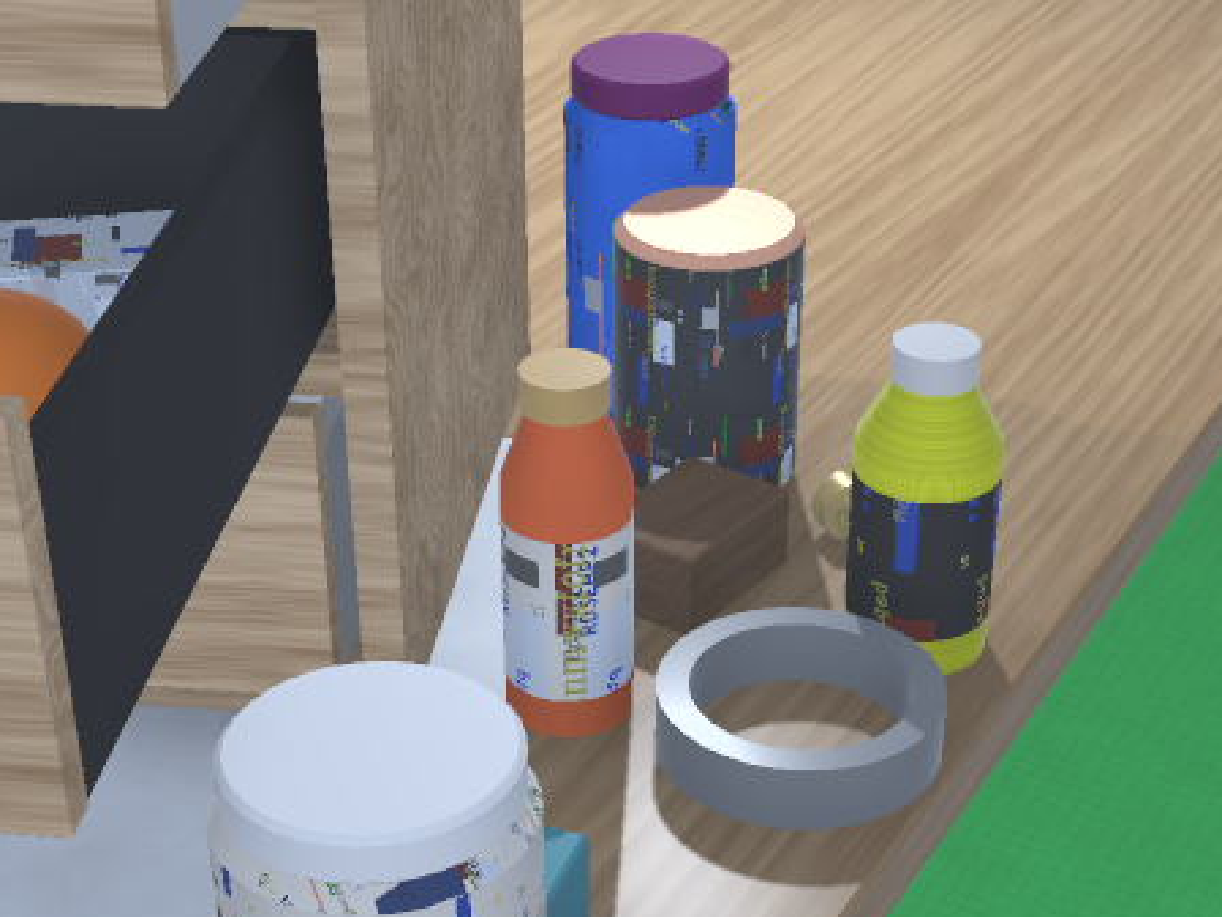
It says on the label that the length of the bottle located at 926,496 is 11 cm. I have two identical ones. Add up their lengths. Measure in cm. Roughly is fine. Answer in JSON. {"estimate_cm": 22}
